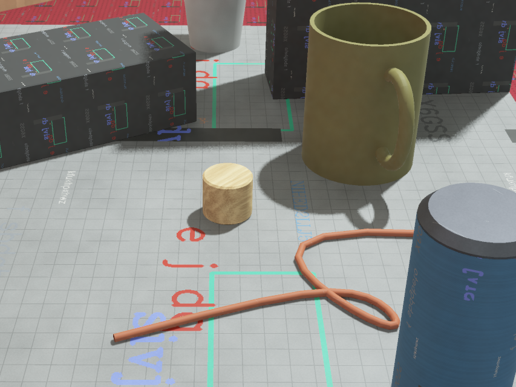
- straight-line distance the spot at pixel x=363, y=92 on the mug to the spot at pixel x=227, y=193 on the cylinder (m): 0.117
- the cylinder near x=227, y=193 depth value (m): 0.572
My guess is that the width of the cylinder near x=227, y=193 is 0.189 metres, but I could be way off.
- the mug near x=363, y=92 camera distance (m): 0.593
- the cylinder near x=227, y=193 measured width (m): 0.033
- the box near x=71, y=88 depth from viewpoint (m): 0.644
